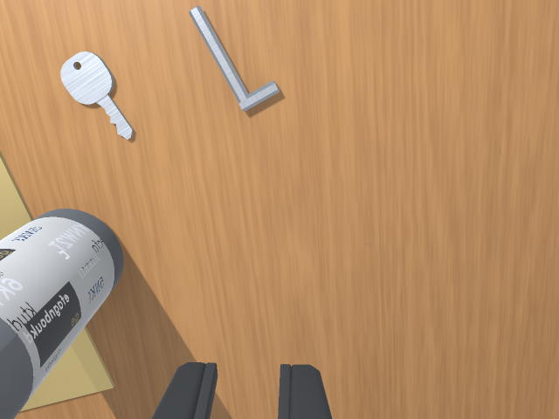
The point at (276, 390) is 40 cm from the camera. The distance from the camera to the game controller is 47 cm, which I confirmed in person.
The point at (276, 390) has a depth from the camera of 40 cm.
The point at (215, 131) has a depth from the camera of 33 cm.
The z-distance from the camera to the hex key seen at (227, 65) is 31 cm.
